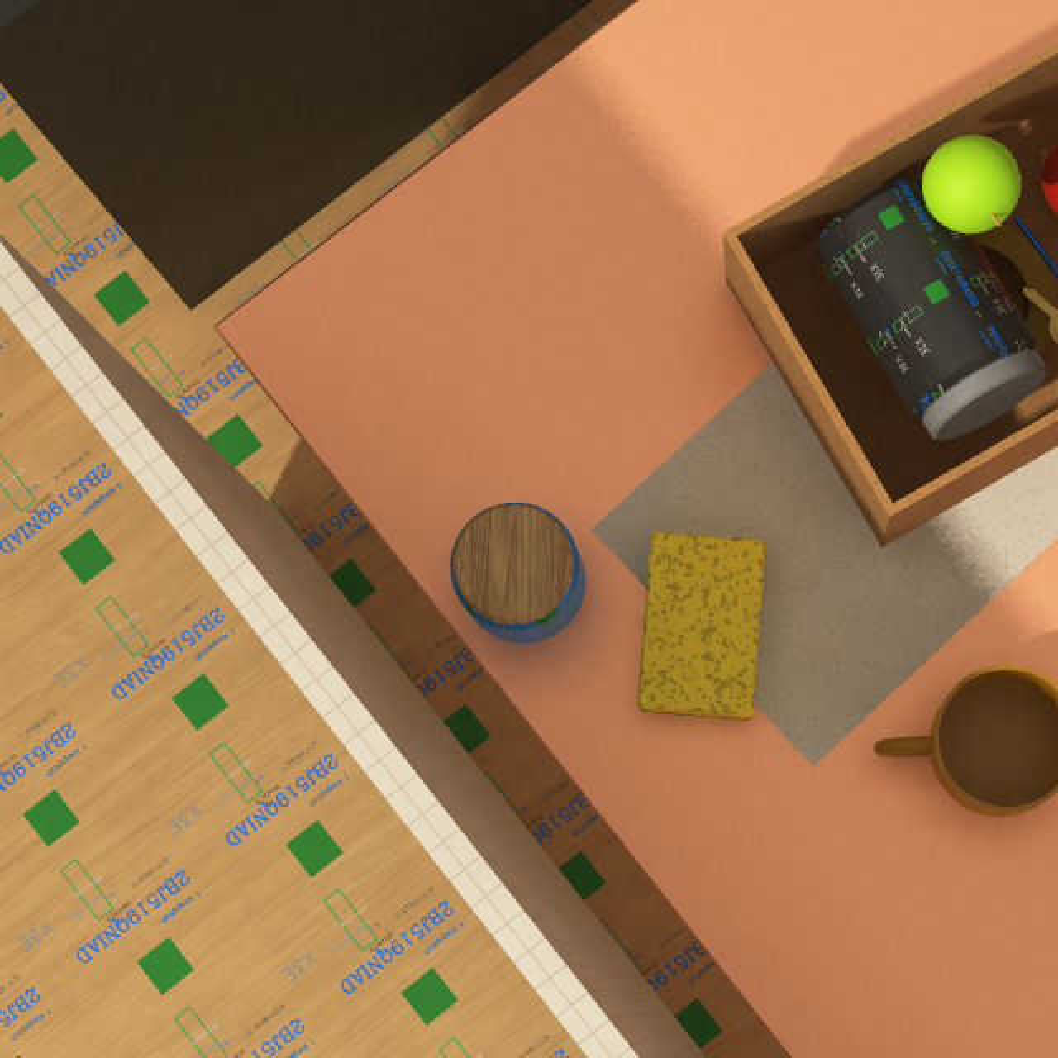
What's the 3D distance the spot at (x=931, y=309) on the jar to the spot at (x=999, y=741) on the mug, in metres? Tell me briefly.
Roughly 0.3 m in a straight line.

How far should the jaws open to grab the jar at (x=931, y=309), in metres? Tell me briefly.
Around 0.09 m across.

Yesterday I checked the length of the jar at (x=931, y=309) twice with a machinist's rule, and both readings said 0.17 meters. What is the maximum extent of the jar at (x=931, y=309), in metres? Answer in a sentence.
I'll go with the given 0.17 m.

